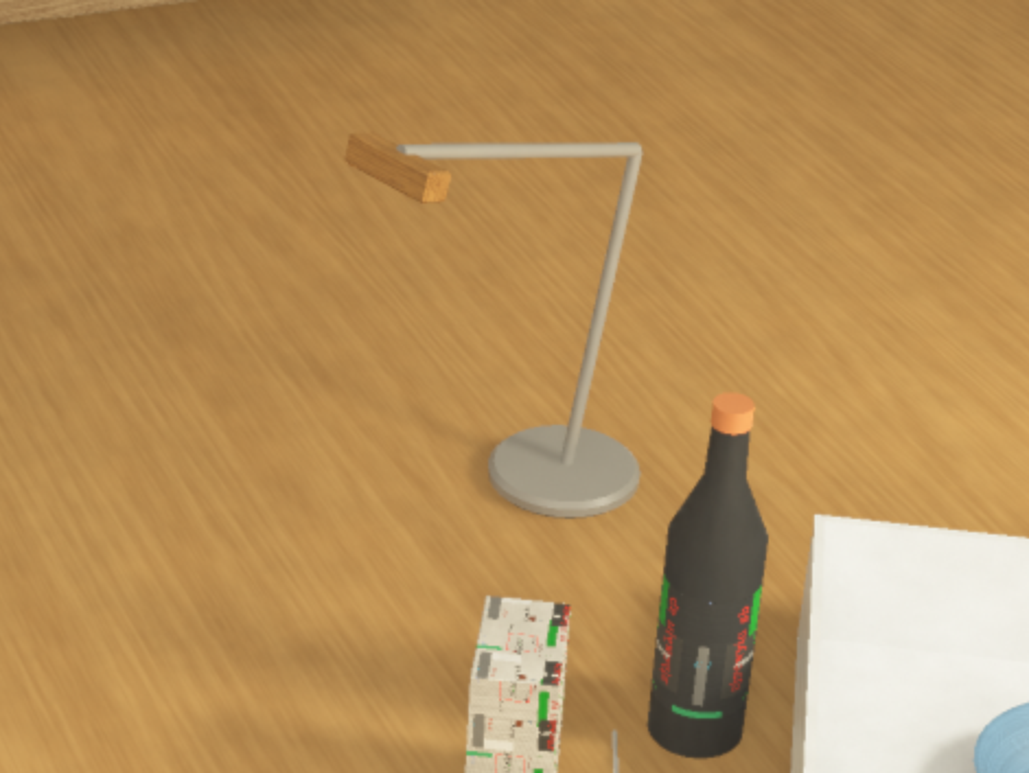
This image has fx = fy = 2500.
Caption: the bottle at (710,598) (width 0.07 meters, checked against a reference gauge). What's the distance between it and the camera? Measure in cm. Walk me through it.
Physical span = 7.0 cm, as given
Edges: (665, 569), (762, 581)
Span in pixels = √((762 - 665)² + (581 - 569)²) = 98 px
Depth = focal length × physical span / span in pixels = 2500 × 7.0 / 98 = 178.6 cm
